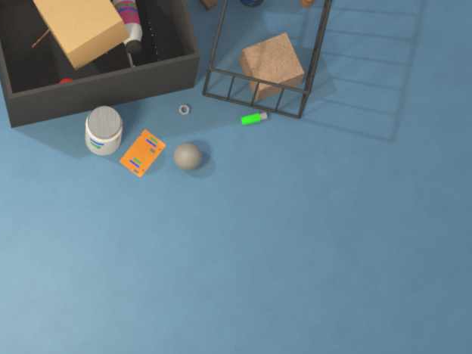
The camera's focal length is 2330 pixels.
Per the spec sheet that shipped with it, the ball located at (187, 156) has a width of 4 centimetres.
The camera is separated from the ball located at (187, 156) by 332 centimetres.
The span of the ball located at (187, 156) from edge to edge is 4 centimetres.
